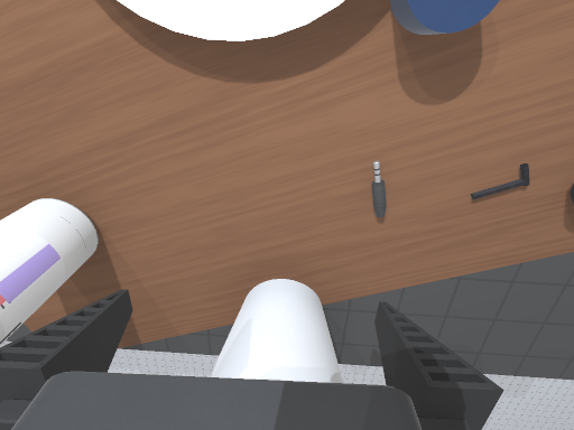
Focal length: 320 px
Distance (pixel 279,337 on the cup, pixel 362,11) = 183 millimetres
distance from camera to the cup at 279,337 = 188 millimetres
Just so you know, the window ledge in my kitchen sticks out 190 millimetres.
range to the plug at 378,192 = 204 millimetres
